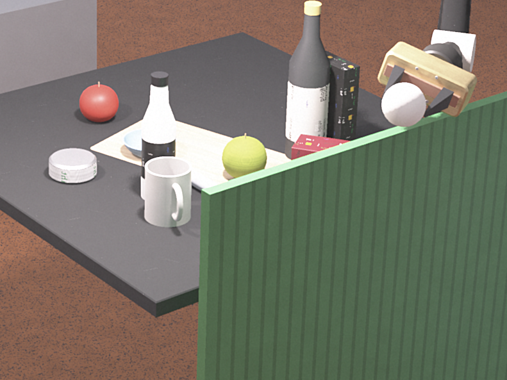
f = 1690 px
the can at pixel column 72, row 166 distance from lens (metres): 3.01
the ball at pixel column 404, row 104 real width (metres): 0.06
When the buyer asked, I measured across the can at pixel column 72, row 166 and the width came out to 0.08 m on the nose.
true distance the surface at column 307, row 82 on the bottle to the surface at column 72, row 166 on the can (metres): 0.43
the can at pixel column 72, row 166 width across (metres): 0.08
